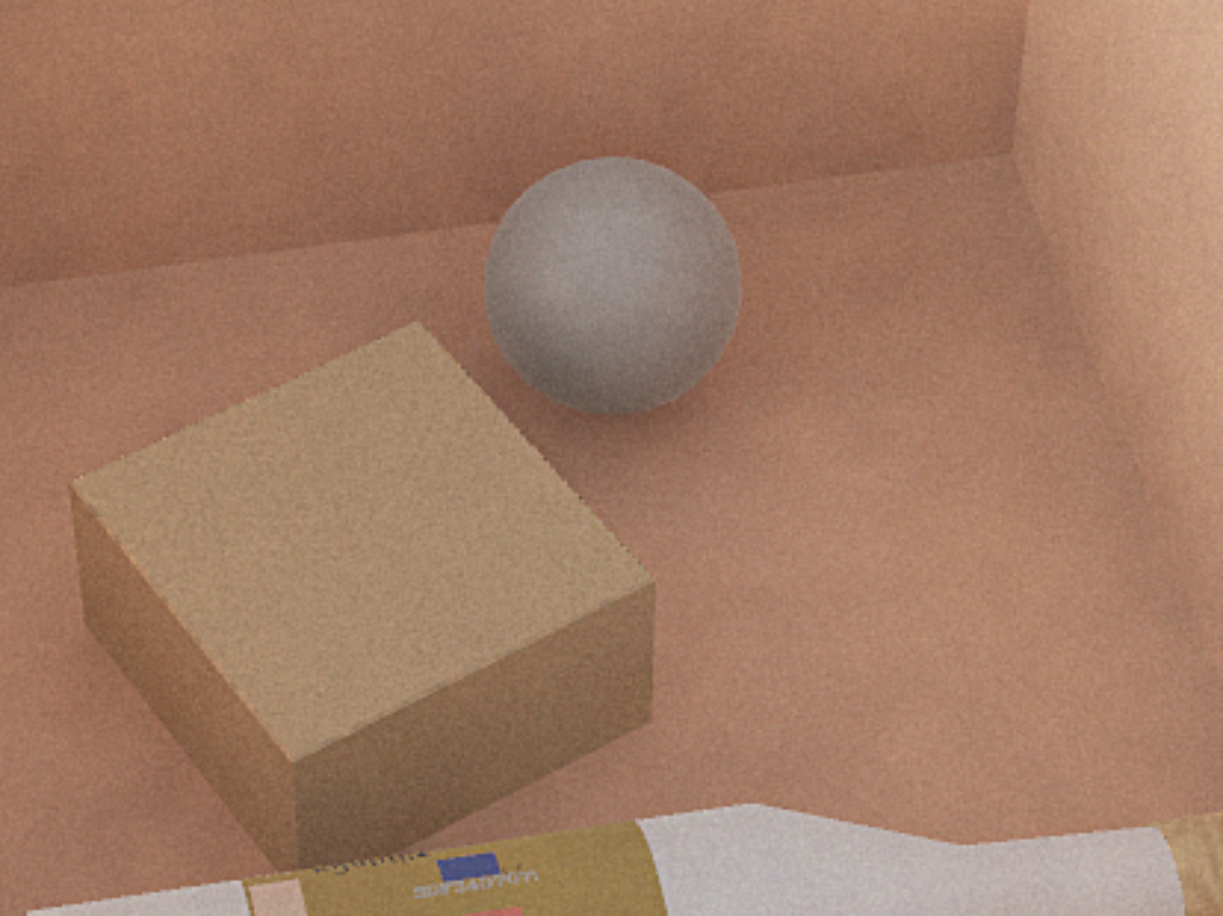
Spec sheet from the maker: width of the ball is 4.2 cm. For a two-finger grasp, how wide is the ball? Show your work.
Actual span = 4.2 cm (your figure)
So the width is 4.2 cm.
